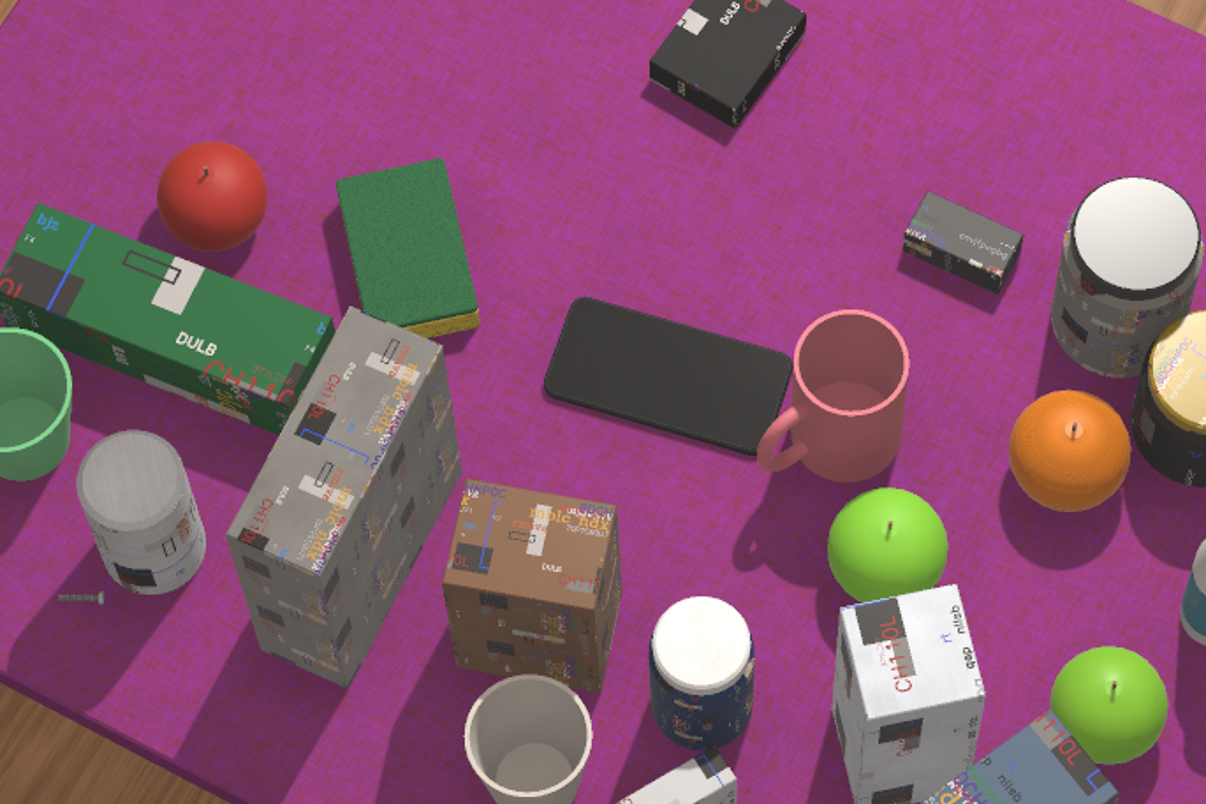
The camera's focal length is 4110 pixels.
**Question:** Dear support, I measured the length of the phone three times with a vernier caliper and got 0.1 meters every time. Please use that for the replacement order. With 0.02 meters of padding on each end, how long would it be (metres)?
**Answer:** 0.14 meters.

